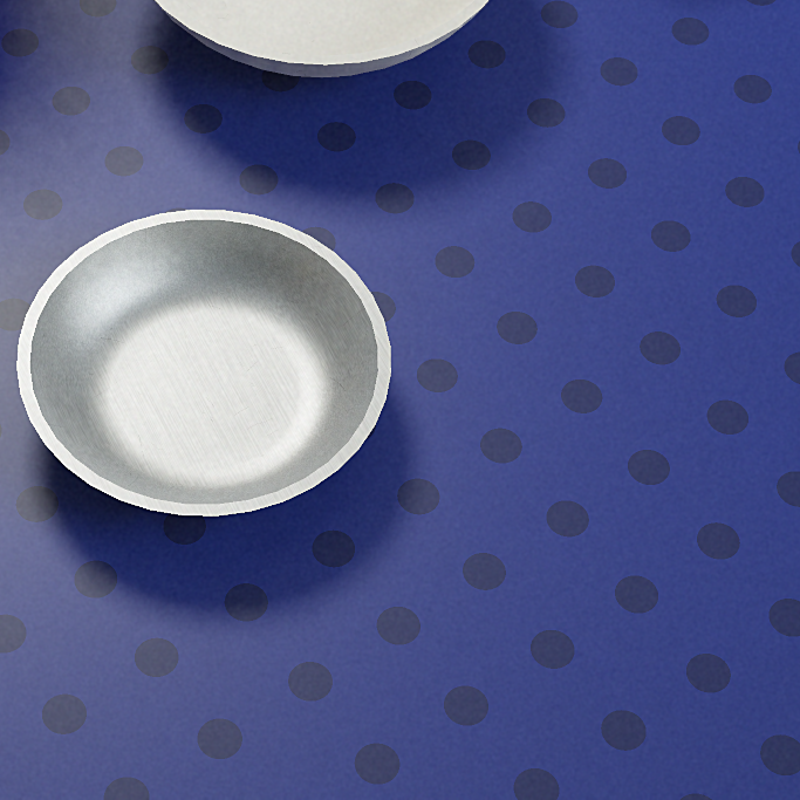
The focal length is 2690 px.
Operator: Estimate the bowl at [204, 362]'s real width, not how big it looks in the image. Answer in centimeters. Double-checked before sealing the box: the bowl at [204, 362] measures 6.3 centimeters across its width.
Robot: 6.3 centimeters
